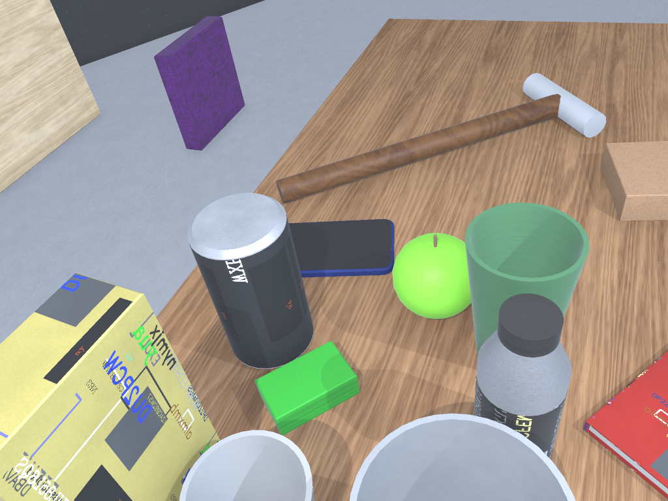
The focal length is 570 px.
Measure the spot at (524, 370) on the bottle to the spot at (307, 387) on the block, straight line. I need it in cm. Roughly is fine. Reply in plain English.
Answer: Measured in 3D, the distance from the spot at (524, 370) on the bottle to the spot at (307, 387) on the block is 16 cm.
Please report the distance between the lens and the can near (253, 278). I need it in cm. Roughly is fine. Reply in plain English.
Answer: The range from the camera to the can near (253, 278) is 36 cm.
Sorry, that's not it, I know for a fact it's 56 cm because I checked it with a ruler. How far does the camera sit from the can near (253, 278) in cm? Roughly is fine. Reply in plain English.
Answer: The range from the camera to the can near (253, 278) is 56 cm.
